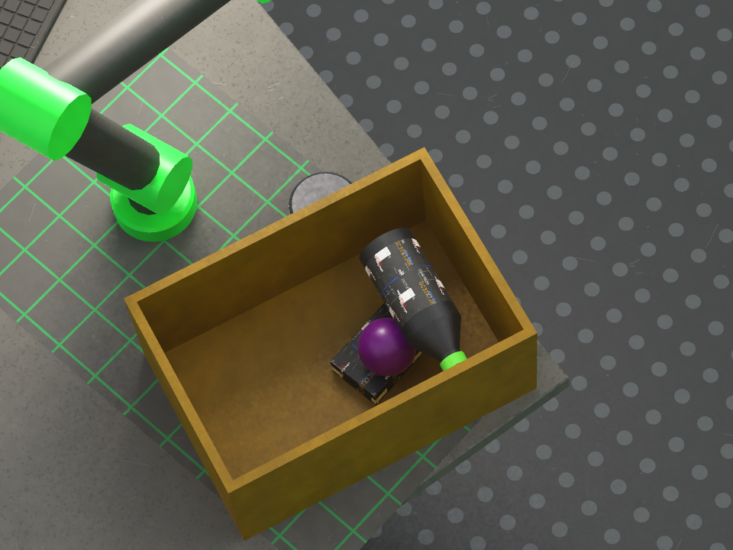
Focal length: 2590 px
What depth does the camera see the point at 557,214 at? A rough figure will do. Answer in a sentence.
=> I'd say 4 m.
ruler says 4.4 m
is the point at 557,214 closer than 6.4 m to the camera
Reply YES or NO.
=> YES
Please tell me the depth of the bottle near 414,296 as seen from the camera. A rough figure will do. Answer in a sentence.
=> The depth is 3.2 m.
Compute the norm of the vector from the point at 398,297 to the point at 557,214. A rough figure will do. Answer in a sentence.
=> It comes to 1.2 m.
